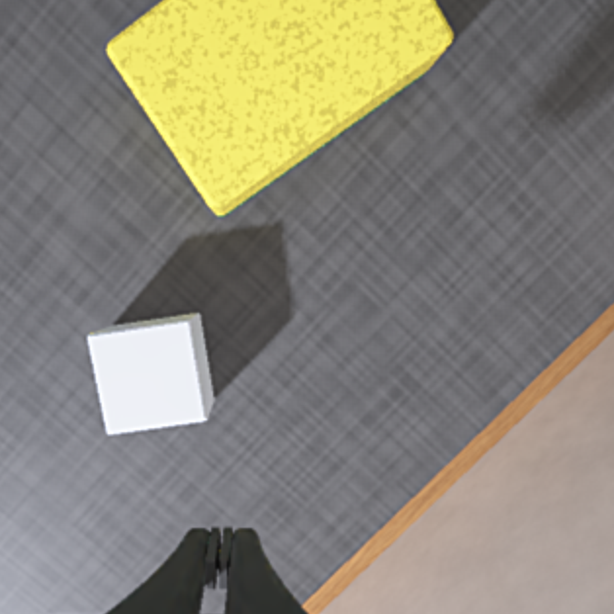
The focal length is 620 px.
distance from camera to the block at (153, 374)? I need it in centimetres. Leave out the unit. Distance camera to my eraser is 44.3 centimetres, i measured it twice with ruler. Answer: 22.8
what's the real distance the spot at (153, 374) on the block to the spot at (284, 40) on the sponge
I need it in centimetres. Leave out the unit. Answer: 12.4
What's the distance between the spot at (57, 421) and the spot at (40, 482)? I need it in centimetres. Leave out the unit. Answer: 3
